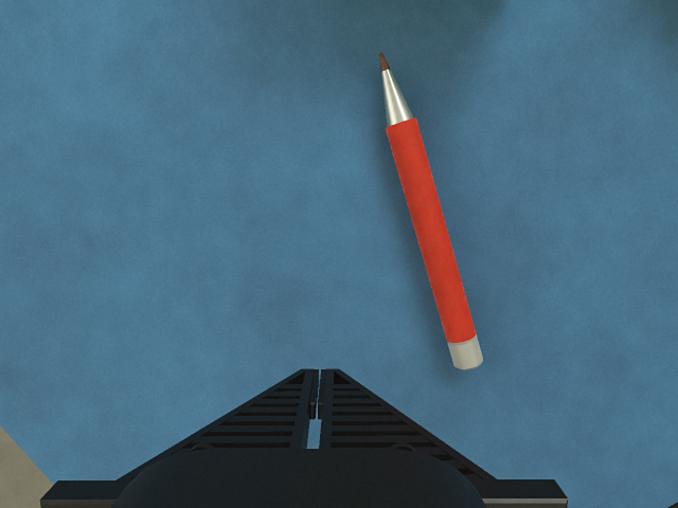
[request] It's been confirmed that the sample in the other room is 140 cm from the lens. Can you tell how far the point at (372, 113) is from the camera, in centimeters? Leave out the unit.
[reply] 15.7
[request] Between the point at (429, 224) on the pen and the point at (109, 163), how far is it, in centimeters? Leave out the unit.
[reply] 11.8
